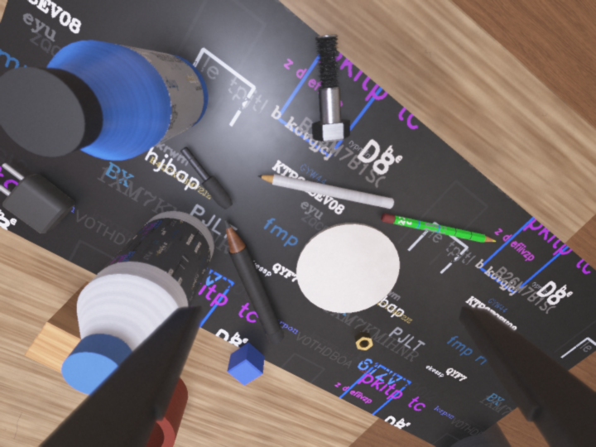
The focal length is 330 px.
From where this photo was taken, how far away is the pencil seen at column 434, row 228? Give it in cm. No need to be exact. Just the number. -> 29
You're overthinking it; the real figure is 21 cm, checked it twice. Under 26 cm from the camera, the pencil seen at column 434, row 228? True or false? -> True.
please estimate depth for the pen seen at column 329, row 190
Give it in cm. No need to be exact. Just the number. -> 20
